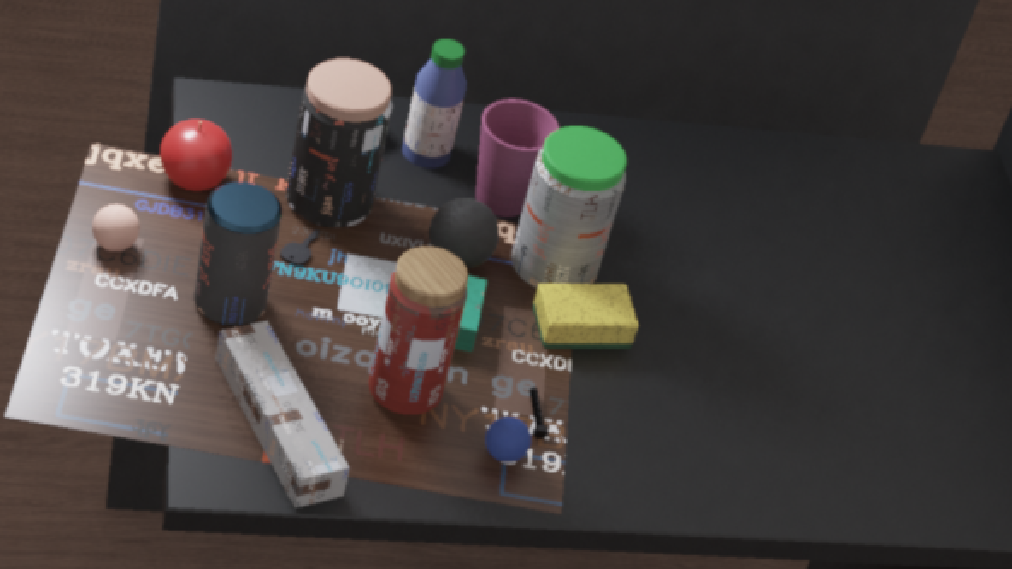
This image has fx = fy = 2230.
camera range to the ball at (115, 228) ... 2.01m.
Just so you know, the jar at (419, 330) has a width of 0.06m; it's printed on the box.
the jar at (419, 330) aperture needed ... 0.06m.
